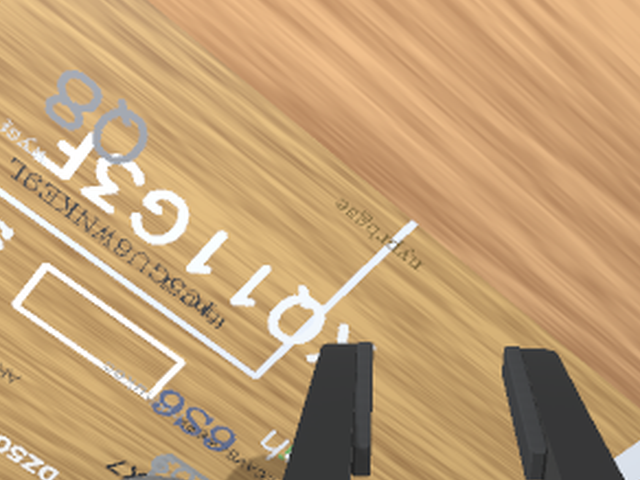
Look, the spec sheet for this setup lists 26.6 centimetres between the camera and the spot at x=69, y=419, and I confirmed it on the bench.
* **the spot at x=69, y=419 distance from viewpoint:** 26.6 centimetres
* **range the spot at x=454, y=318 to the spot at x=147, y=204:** 8 centimetres
